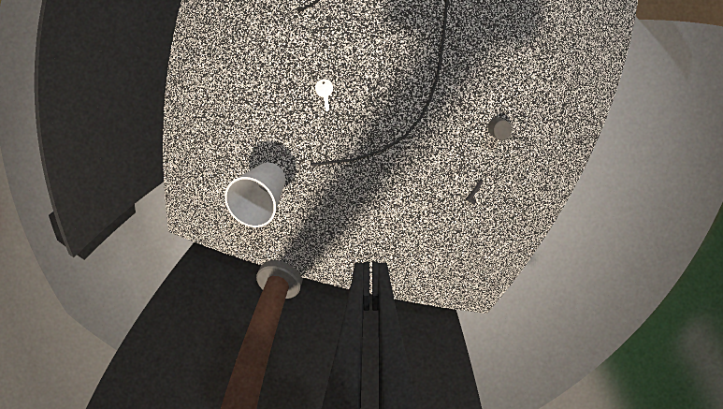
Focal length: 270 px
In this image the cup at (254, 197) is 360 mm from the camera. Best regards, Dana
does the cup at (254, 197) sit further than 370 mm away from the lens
No

